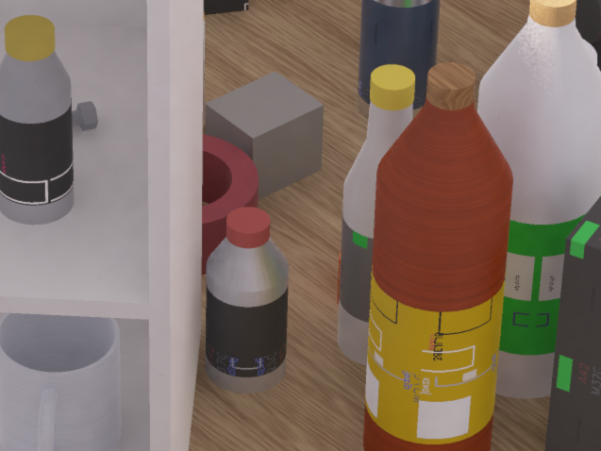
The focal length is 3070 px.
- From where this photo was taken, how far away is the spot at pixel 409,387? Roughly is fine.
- It's about 2 m away.
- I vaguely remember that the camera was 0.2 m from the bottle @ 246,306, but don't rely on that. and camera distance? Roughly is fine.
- Maybe 2.1 m.
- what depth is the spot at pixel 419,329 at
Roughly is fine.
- Roughly 2 m.
